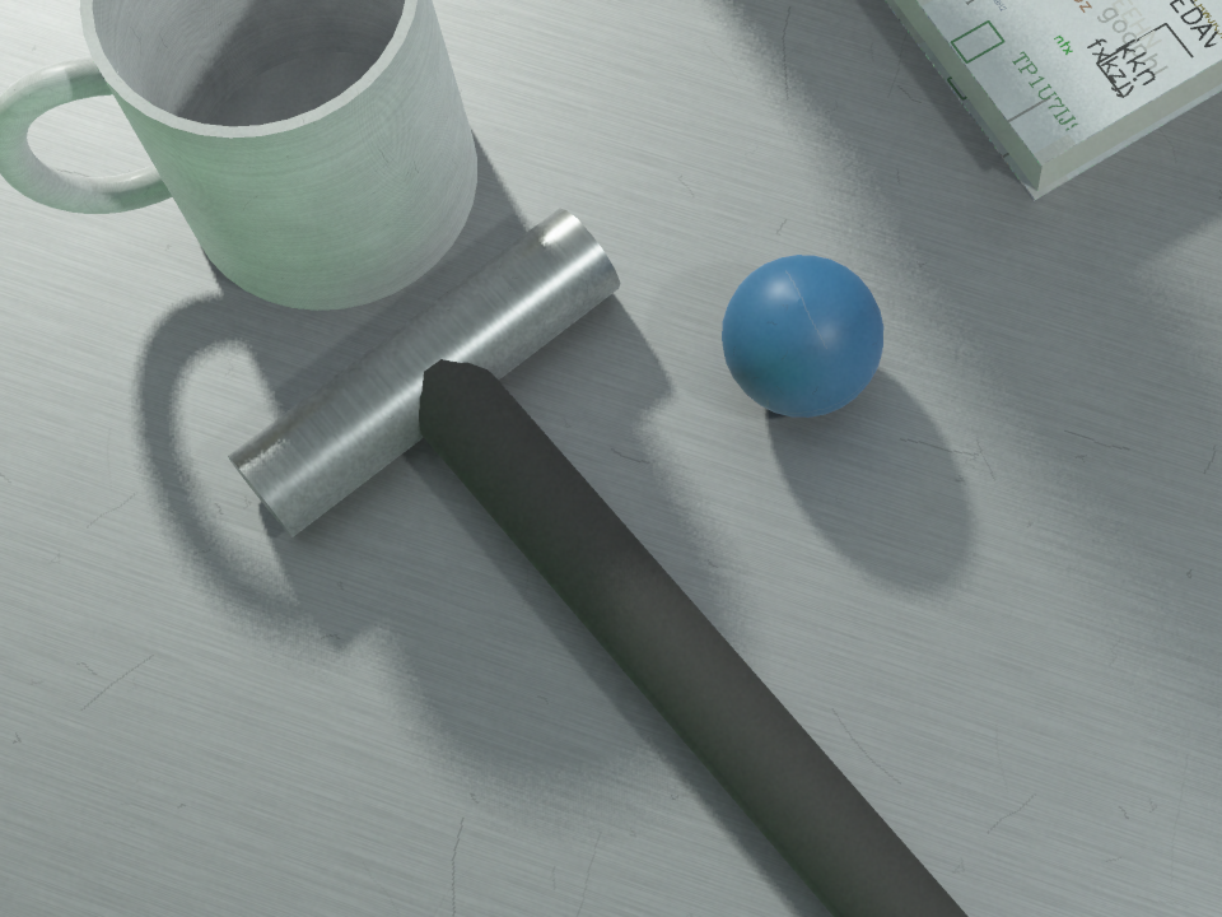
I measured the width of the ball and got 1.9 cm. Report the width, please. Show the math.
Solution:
Real span = 1.9 cm (given)
No estimate is needed, so the answer is 1.9 cm.
